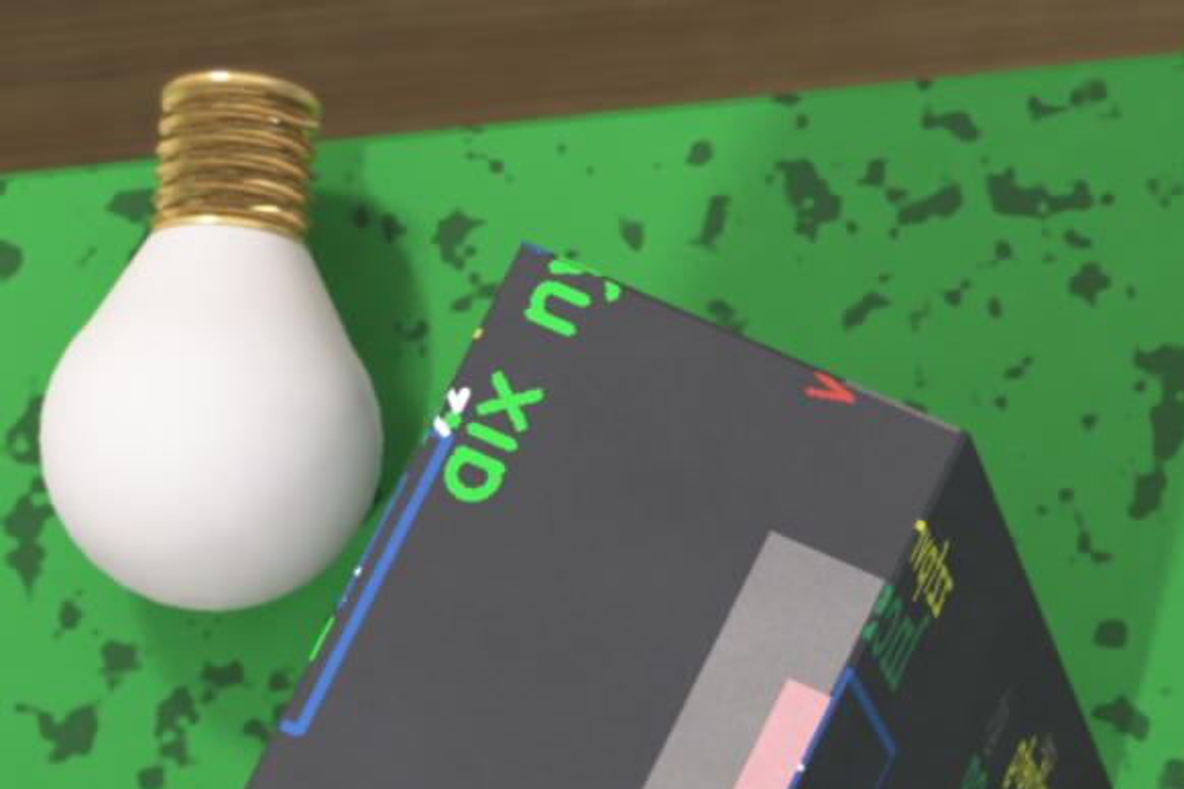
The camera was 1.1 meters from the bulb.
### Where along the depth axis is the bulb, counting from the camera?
The answer is 1.1 meters.

